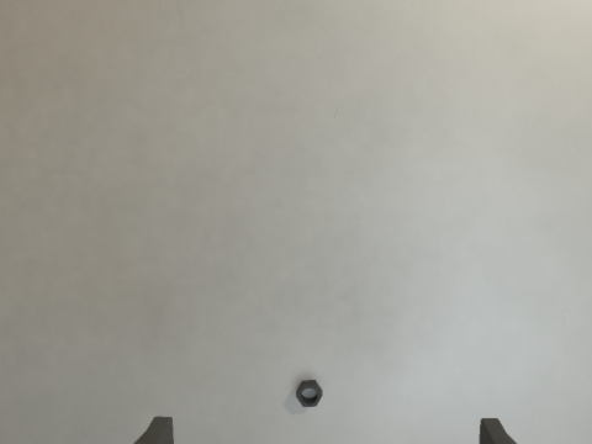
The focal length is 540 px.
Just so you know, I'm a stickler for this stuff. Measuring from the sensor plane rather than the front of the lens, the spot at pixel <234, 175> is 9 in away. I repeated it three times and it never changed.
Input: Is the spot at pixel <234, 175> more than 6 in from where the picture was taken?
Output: yes
